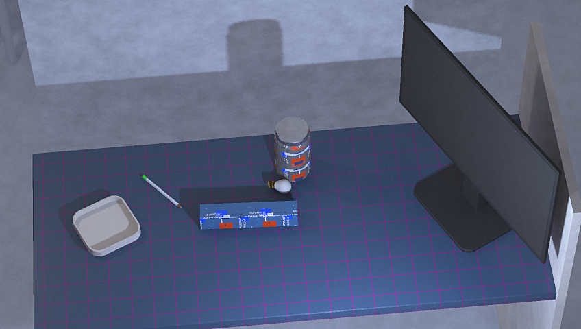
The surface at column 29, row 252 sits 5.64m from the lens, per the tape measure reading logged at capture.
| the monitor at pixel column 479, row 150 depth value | 4.38m |
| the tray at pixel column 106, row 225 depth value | 4.6m |
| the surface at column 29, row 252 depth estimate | 5.64m |
